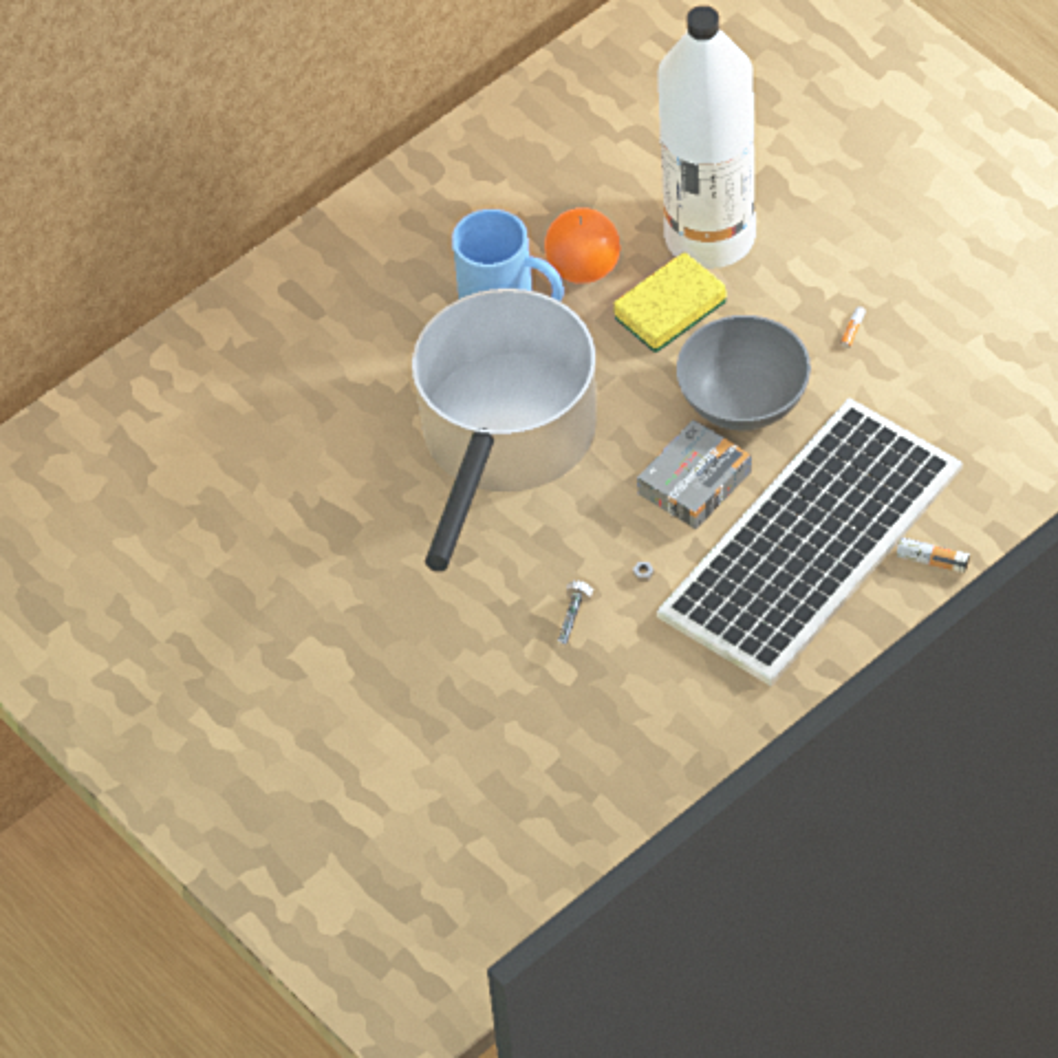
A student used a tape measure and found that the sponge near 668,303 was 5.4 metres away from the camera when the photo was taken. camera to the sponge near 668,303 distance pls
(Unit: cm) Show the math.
Distance ≈ 540.0 cm (as stated)
There's nothing to calculate: the depth is 540.0 cm.
